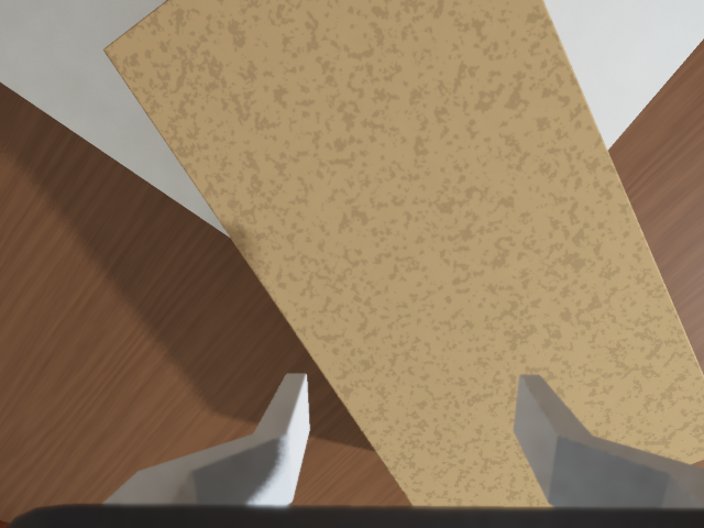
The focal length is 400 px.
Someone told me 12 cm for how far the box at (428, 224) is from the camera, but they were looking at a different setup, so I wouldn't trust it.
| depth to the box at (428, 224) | 13.6 cm |
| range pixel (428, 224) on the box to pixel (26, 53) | 19.4 cm |
